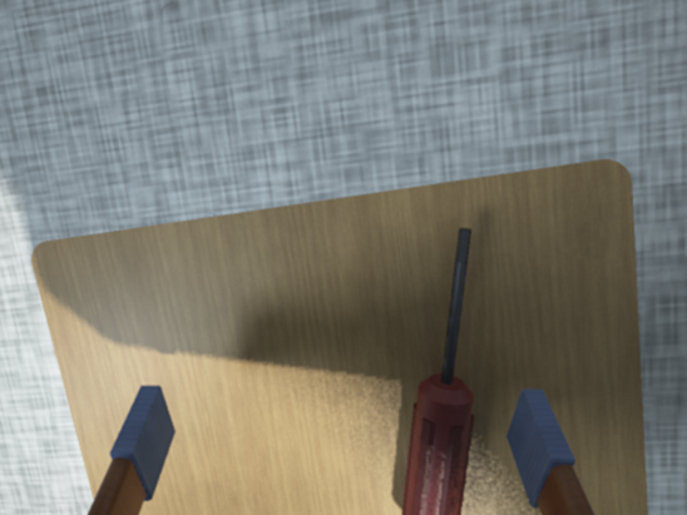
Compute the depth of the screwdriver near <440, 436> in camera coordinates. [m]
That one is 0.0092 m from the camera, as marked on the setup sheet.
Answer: It looks closer to 0.138 m, so I'd double-check that 0.0092 m.
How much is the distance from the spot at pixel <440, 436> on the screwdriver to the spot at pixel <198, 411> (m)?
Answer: 0.088 m
